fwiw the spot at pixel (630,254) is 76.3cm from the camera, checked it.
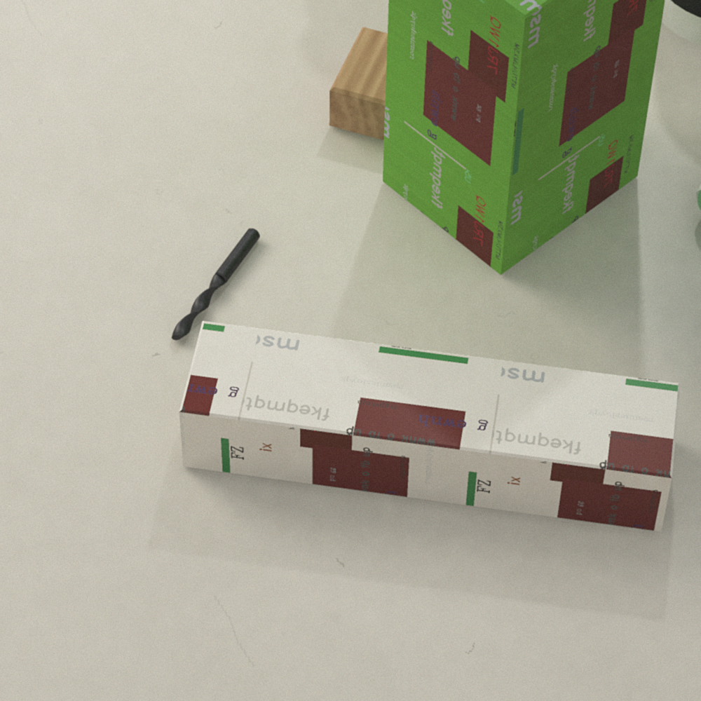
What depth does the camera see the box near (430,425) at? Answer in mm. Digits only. 684
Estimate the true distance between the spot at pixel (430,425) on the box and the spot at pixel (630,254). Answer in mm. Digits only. 116
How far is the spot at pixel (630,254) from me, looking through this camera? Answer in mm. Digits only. 763
